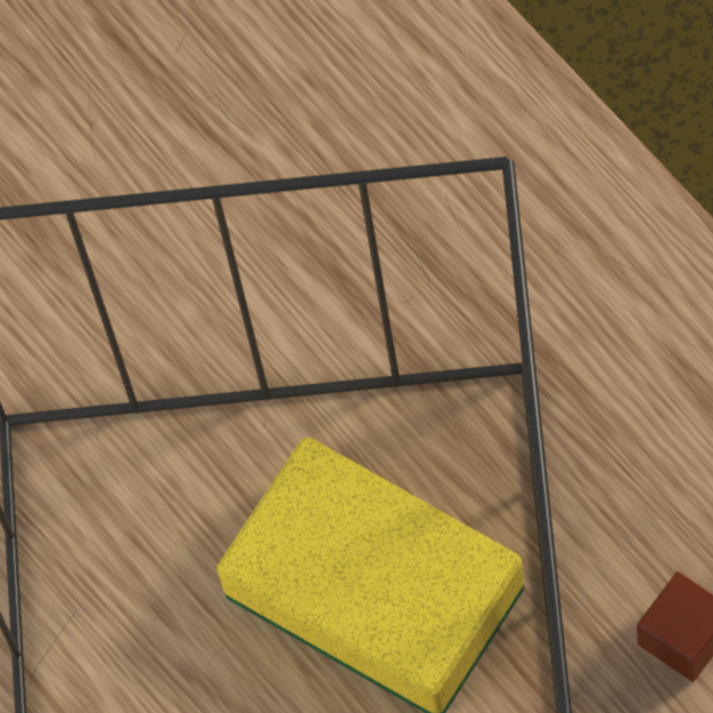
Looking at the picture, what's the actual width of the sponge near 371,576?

0.07m

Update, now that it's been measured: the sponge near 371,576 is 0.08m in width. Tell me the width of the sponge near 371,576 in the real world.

0.08m

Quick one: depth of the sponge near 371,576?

1.81m

